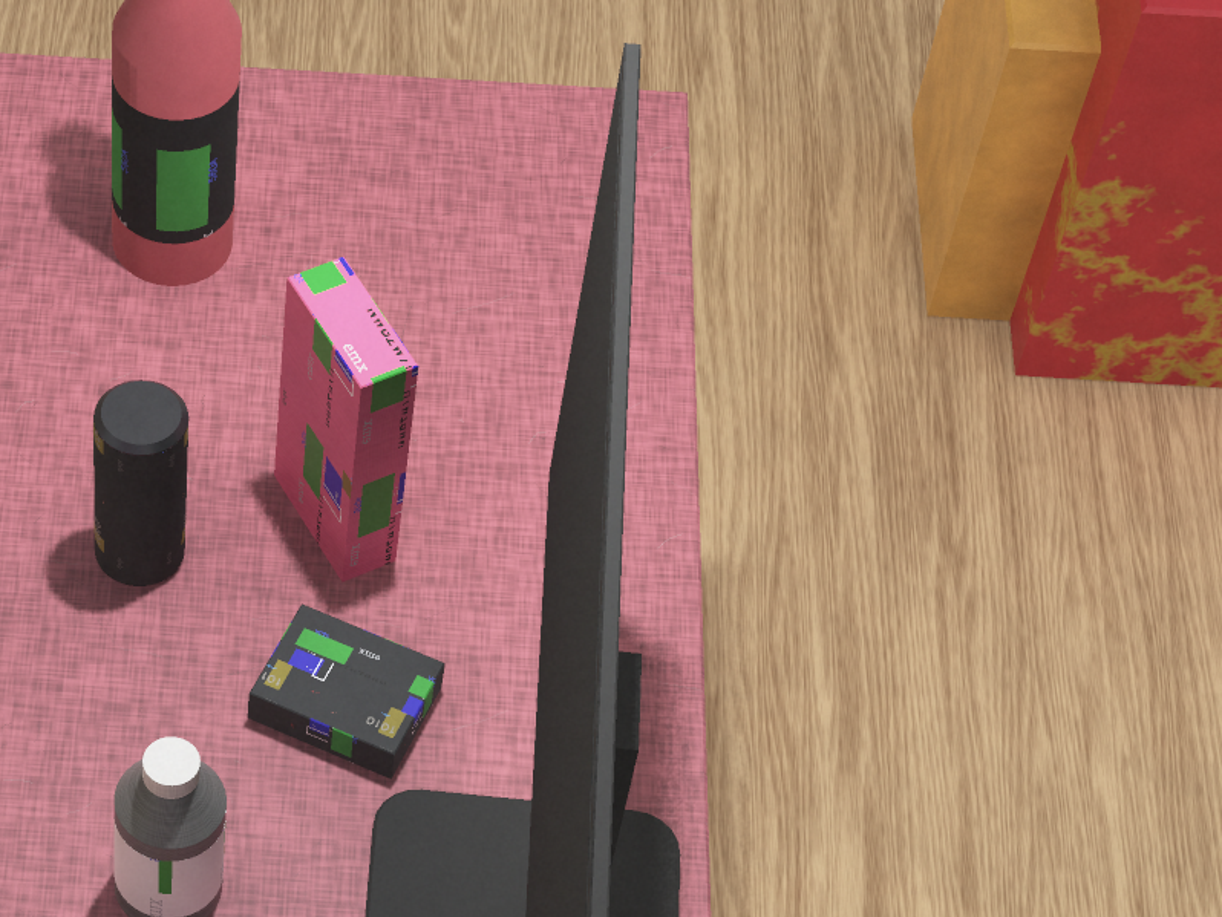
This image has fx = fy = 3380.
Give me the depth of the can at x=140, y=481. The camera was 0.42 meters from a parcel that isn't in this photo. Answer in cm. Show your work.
True span ≈ 5.2 cm
Edge pixels: (94, 482), (186, 482)
Apparent span = 186 - 94 = 92 px
Distance from the camera = focal length · true span / apparent span = 3380 · 5.2 / 92 = 191.0 cm
